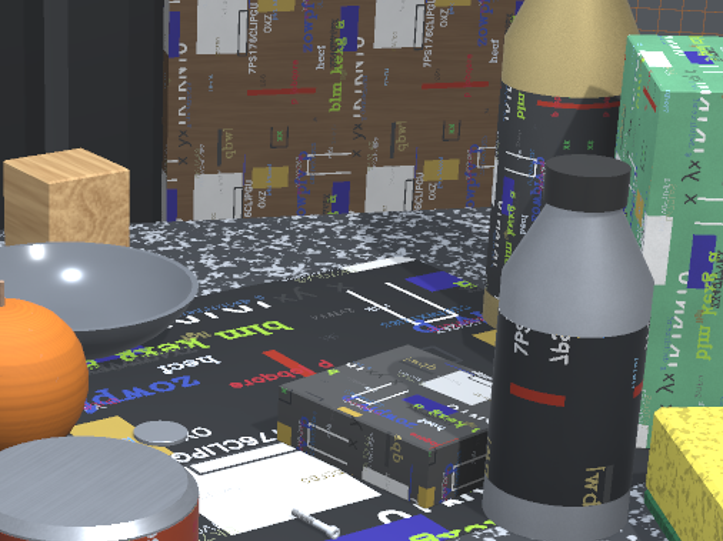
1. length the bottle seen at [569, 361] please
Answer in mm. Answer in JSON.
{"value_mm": 143}
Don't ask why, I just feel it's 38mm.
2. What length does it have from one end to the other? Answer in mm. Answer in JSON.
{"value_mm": 143}
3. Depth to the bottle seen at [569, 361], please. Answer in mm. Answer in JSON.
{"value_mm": 710}
